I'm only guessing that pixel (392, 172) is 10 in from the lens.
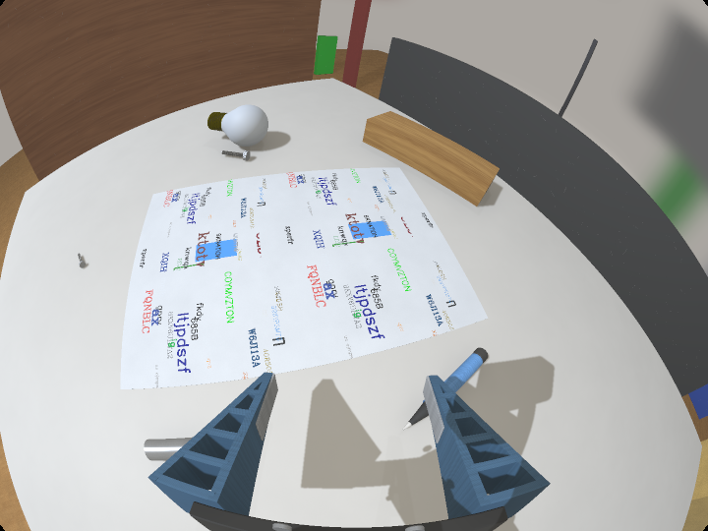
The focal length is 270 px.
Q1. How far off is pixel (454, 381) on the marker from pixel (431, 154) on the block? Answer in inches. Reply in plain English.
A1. The distance is about 9.9 in.

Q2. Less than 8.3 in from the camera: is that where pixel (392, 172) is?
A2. nope

